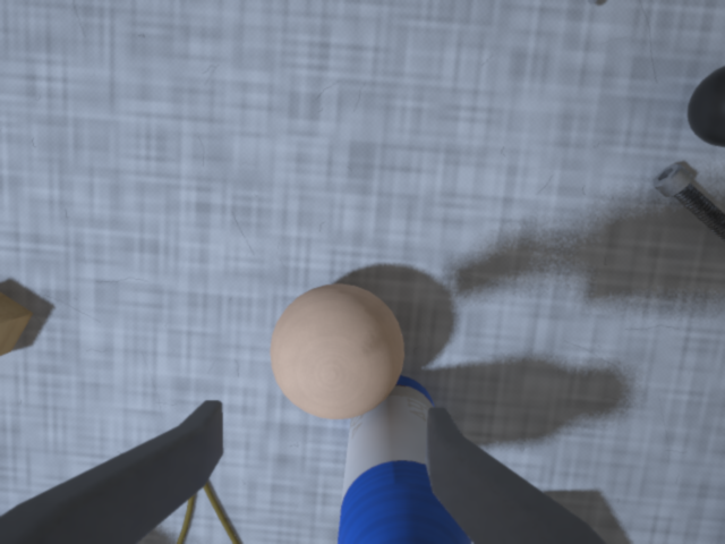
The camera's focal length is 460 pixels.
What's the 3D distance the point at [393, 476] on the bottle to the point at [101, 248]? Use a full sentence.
As the crow flies, the point at [393, 476] on the bottle to the point at [101, 248] is 20.4 cm.
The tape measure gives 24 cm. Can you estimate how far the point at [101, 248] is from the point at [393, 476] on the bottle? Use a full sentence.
The Euclidean distance from the point at [393, 476] on the bottle to the point at [101, 248] measures 24 cm.
